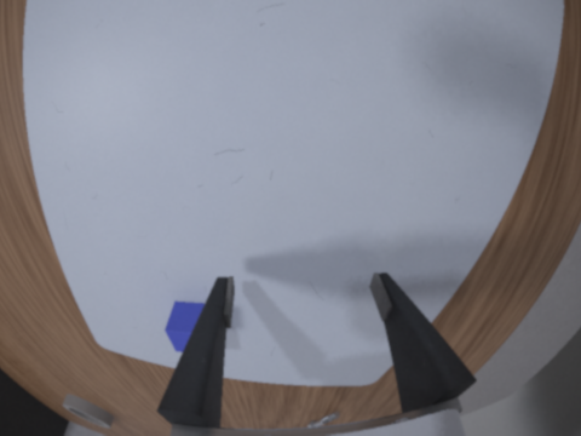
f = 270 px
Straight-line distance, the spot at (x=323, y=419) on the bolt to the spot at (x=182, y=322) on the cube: 0.237 m.
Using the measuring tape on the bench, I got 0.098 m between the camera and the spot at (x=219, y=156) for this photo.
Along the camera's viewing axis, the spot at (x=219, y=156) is 0.098 m out.
